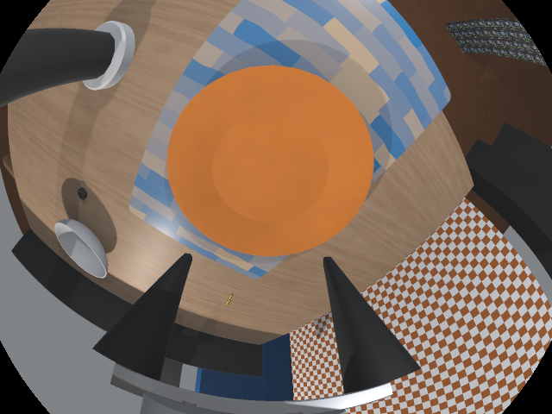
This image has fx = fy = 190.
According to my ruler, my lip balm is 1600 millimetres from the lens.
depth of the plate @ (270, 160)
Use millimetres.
The depth of the plate @ (270, 160) is 208 millimetres.
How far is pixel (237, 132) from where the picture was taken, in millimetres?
Relative to the camera, pixel (237, 132) sits at a depth of 188 millimetres.
